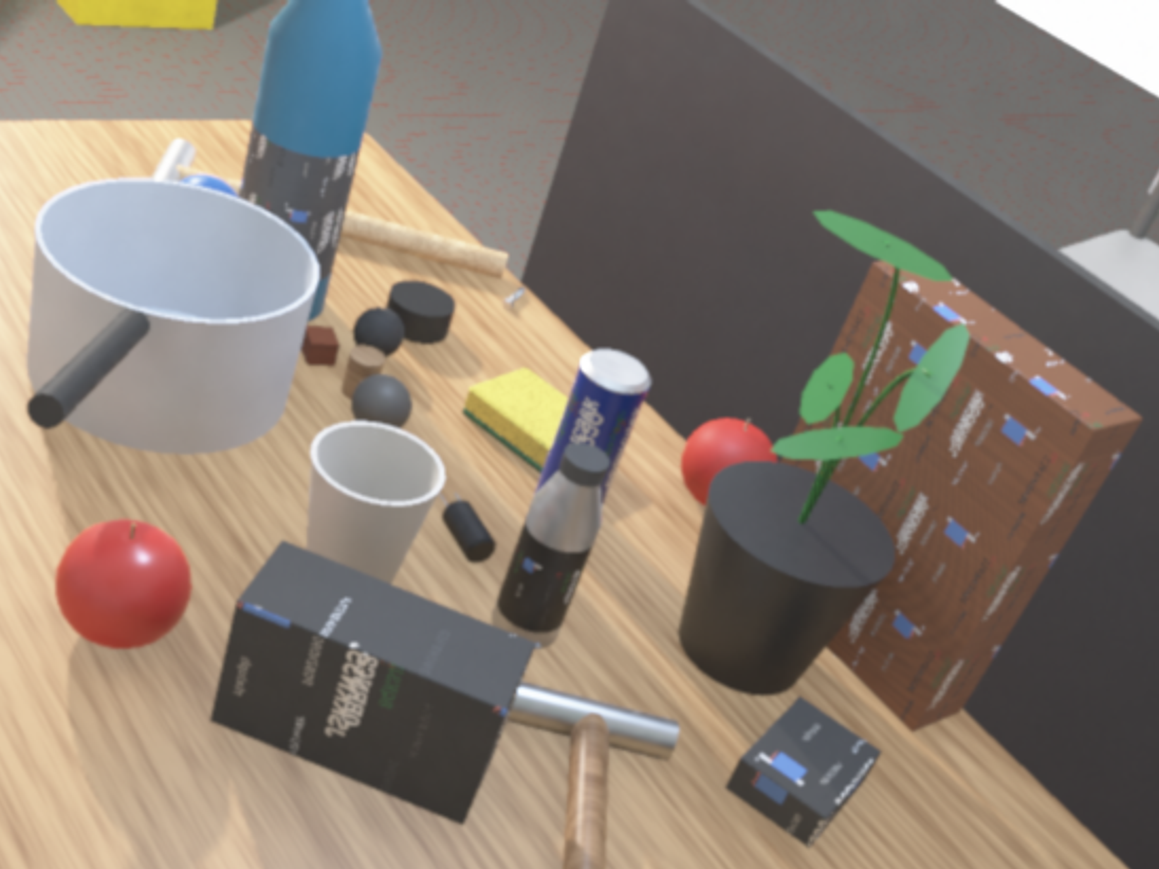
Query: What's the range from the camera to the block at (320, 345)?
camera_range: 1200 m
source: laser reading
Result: About 1216 mm, going by the photo. Is 1200 m a typo?
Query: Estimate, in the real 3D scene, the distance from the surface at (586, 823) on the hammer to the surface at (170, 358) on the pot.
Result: 430 mm
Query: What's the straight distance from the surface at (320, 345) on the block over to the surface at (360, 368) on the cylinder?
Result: 53 mm
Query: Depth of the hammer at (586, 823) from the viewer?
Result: 878 mm
